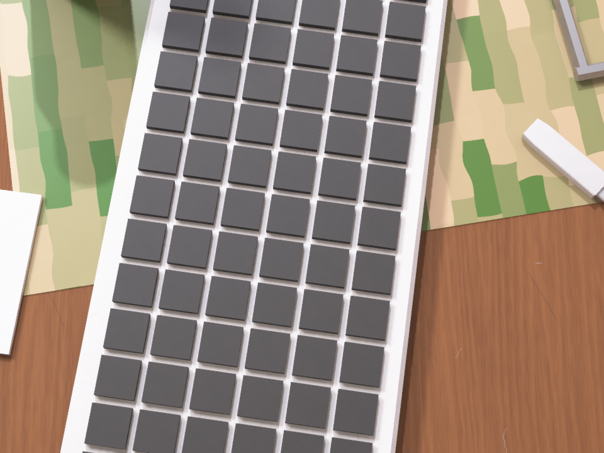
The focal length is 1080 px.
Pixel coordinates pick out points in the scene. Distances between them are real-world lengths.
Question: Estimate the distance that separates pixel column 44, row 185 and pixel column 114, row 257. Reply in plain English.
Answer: Straight-line distance, pixel column 44, row 185 to pixel column 114, row 257: 5.1 centimeters.

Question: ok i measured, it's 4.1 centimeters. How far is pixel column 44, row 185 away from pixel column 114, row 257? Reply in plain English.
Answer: The straight-line distance between pixel column 44, row 185 and pixel column 114, row 257 is 4.1 centimeters.

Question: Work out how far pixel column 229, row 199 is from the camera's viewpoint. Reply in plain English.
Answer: The camera sees pixel column 229, row 199 at a depth of 36.1 centimeters.

